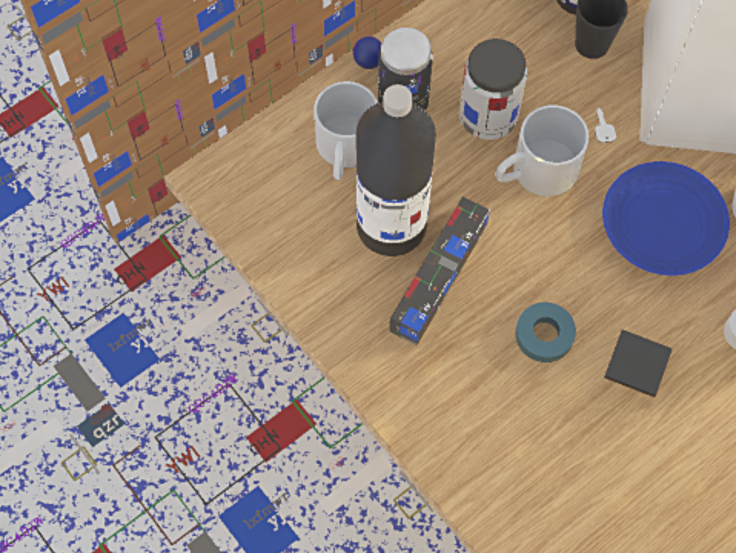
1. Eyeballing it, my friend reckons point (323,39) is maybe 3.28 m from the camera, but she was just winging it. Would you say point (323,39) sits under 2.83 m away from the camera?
yes
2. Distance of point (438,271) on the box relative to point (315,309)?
A string stretched from point (438,271) on the box to point (315,309) would measure 0.16 m.
